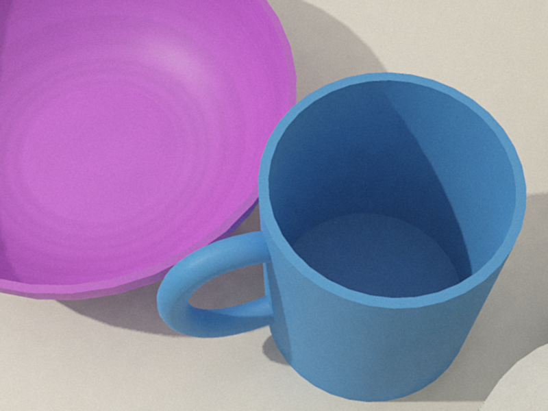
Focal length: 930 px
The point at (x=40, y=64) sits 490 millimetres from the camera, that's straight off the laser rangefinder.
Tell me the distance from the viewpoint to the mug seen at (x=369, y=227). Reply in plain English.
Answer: The range from the camera to the mug seen at (x=369, y=227) is 450 millimetres.
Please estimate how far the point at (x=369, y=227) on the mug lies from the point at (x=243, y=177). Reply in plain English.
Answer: The direct distance between the point at (x=369, y=227) on the mug and the point at (x=243, y=177) works out to 66 millimetres.
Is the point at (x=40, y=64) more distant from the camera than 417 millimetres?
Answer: Yes
